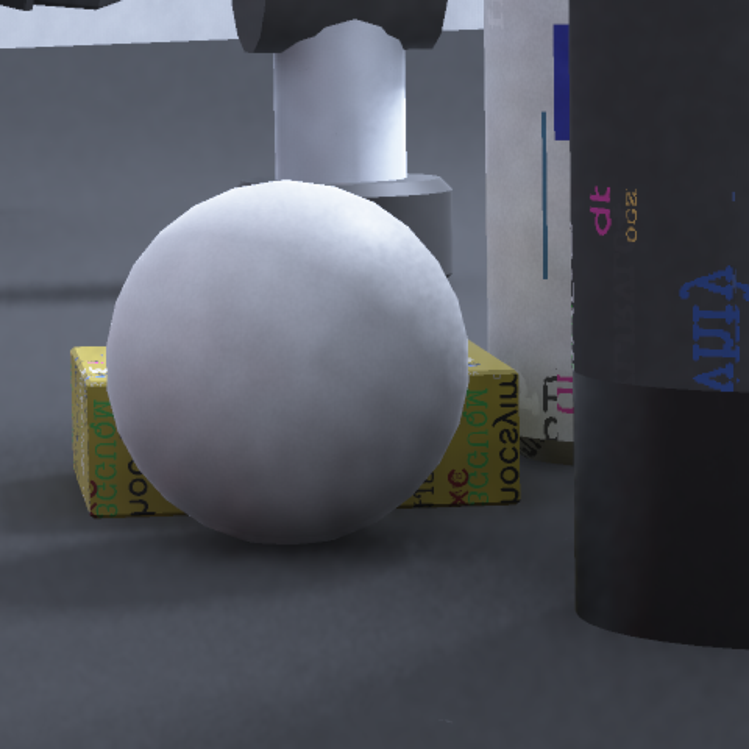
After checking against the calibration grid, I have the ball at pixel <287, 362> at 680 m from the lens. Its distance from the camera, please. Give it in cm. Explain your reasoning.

680 m can't be right, so I'll go by the picture.
Physical size ≈ 6.5 cm
Edge pixels: (106, 362), (467, 362)
Size in the image = 467 − 106 = 361 px
Focal length ≈ 3790 px
Distance from the camera = focal length × physical size / size in the image = 3790 × 6.5 / 361 = 68.2 cm
